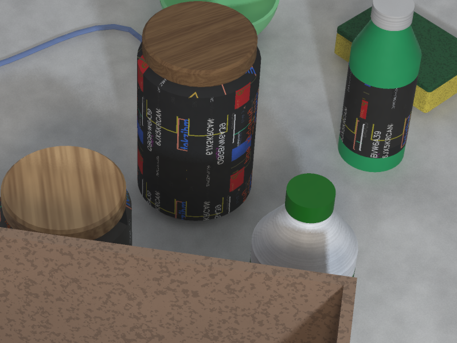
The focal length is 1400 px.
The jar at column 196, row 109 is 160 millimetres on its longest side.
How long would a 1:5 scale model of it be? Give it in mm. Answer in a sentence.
It works out to 32 millimetres.
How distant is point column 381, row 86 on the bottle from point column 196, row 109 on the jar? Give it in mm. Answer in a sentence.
As the crow flies, point column 196, row 109 on the jar to point column 381, row 86 on the bottle is 150 millimetres.
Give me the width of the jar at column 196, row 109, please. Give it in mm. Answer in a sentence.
Width-wise, the jar at column 196, row 109 comes in at 84 millimetres.
